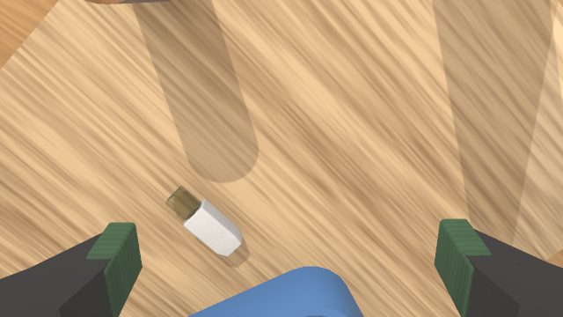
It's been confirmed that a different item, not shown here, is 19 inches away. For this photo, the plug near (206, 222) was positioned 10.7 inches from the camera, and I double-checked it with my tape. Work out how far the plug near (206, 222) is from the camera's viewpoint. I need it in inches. 10.7
